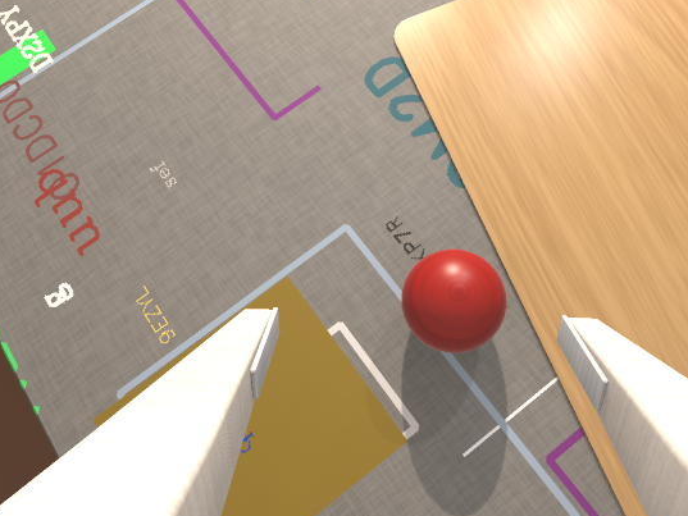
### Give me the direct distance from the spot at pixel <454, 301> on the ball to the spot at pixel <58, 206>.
My estimate is 8.1 inches.

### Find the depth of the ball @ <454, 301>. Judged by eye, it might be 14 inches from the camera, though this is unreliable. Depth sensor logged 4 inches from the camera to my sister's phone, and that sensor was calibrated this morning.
It's 7.2 inches away.

